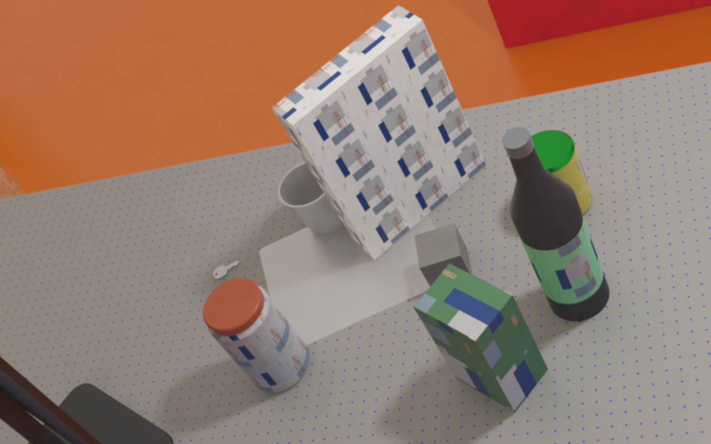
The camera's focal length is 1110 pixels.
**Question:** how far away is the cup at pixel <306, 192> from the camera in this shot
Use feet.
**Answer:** 5.3 ft

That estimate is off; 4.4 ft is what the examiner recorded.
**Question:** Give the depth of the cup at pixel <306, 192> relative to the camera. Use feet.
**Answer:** 4.4 ft

